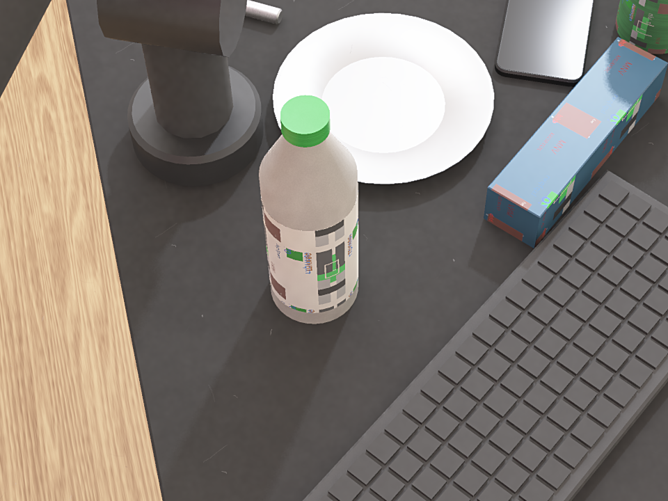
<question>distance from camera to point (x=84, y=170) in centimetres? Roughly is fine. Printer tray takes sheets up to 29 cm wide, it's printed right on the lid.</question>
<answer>194 cm</answer>
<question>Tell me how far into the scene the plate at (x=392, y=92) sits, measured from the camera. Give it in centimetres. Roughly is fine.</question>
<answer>107 cm</answer>
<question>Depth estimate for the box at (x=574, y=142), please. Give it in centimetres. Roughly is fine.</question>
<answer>100 cm</answer>
